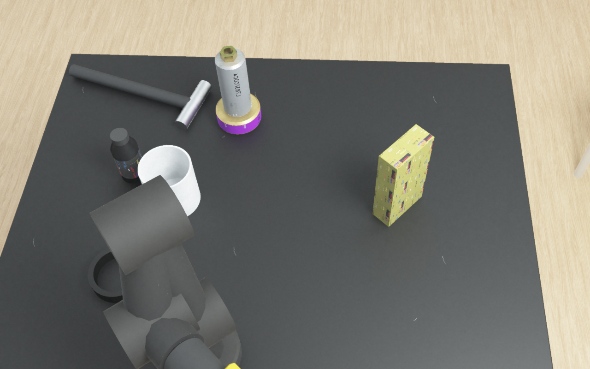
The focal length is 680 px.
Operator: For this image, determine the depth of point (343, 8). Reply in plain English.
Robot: That's 2711 mm.
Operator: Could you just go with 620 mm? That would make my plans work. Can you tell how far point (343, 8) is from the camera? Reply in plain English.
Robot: Close to 2711 mm.
